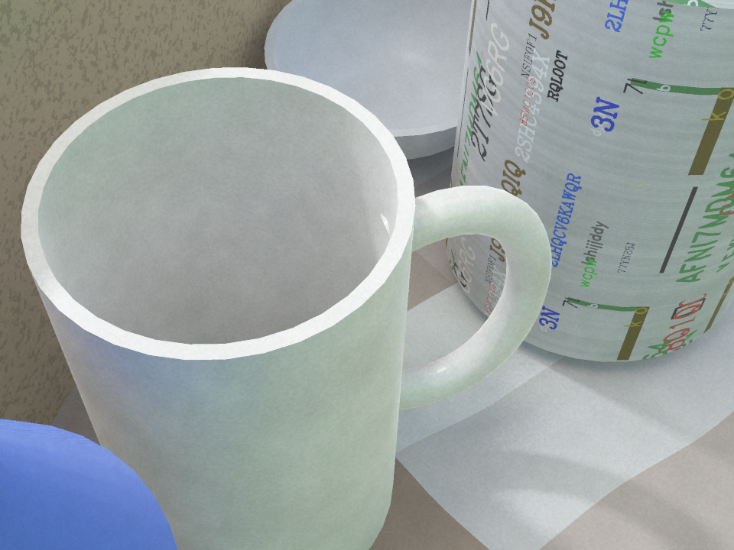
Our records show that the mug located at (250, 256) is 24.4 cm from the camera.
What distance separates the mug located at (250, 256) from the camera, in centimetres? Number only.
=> 24.4
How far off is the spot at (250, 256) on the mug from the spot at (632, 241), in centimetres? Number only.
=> 9.2
